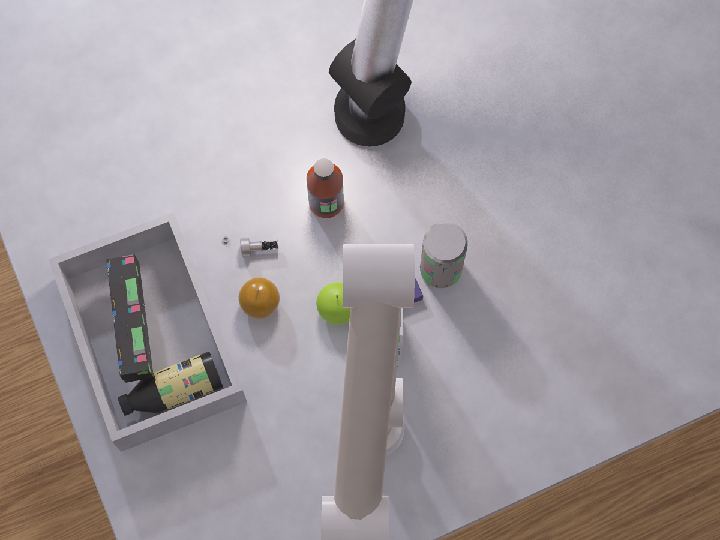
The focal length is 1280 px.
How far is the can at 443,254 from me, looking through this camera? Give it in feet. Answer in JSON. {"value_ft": 6.1}
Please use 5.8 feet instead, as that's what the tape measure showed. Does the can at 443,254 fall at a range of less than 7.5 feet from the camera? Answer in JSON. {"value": true}
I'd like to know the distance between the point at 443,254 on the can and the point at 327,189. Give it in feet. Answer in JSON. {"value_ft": 0.6}
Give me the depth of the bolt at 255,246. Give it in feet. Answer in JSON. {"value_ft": 6.1}
